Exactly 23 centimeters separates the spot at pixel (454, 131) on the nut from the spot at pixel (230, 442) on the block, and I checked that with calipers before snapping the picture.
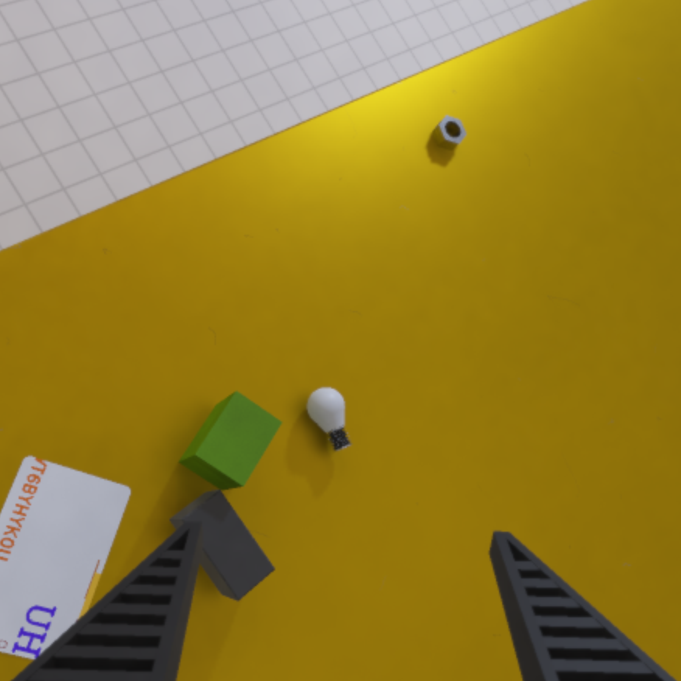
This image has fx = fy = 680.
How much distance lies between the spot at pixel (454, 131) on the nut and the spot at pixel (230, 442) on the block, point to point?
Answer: As the crow flies, the spot at pixel (454, 131) on the nut to the spot at pixel (230, 442) on the block is 23 centimeters.
